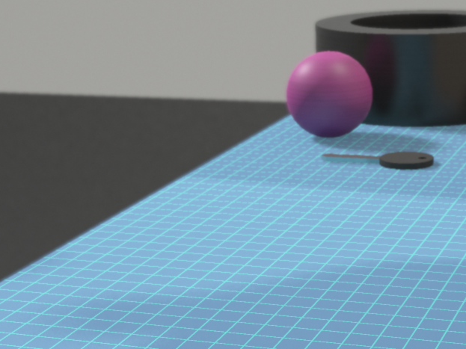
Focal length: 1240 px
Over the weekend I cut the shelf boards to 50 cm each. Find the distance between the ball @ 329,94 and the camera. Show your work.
True size ≈ 4.1 cm
Opposite edges: (286, 94), (372, 94)
Apparent size = 372 − 286 = 86 px
Depth = focal length × true size / apparent size = 1240 × 4.1 / 86 = 59.1 cm
